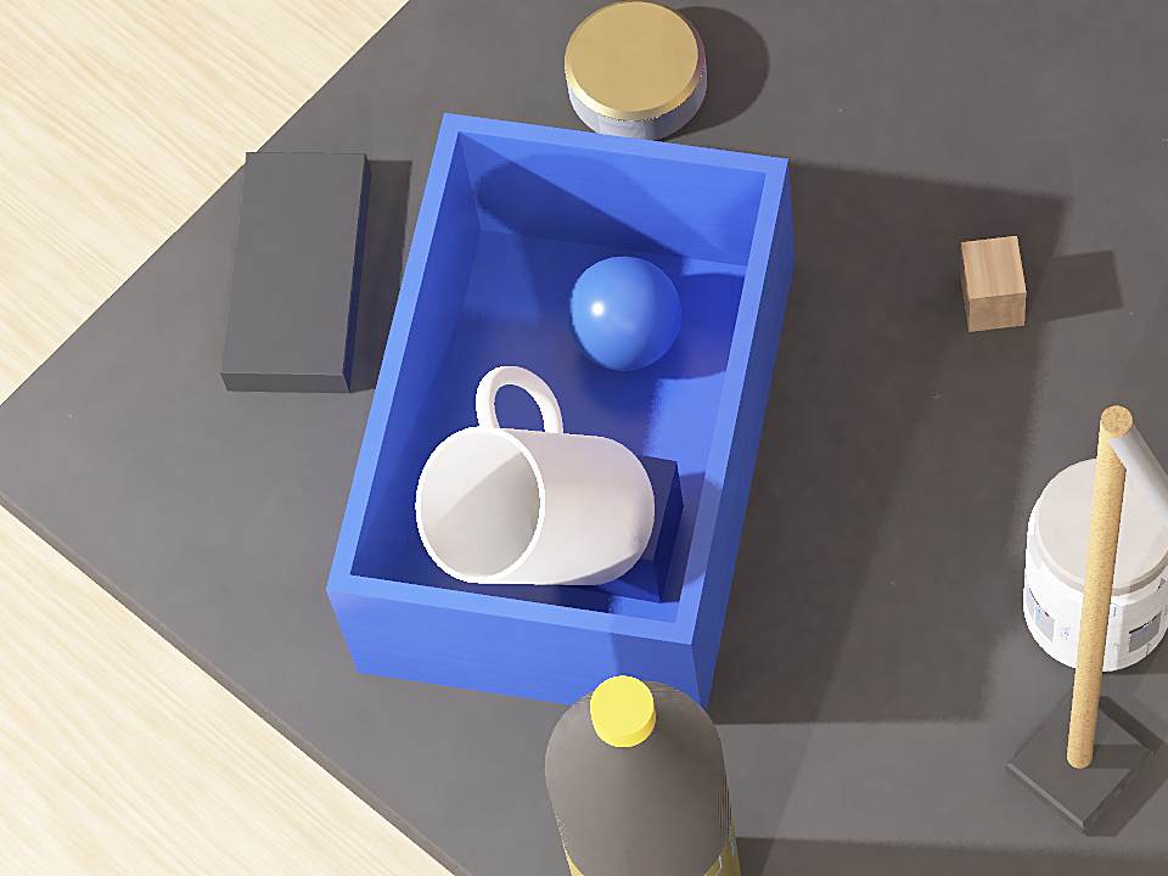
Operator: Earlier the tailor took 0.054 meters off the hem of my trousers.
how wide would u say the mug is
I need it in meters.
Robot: 0.13
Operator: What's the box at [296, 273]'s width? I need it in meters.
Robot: 0.08
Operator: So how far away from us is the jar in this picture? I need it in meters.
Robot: 1.92
